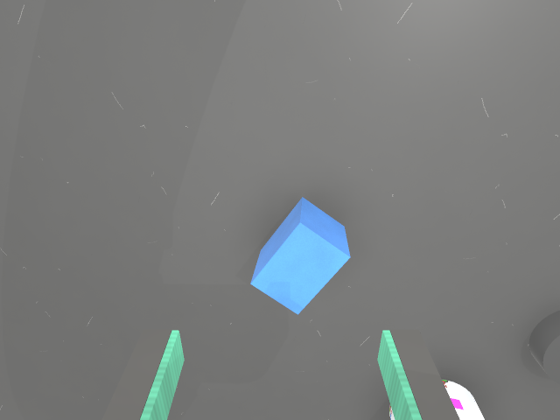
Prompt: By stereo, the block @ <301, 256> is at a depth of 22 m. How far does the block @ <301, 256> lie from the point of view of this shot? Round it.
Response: That 22 m doesn't fit this picture. I'd estimate 22 centimetres.

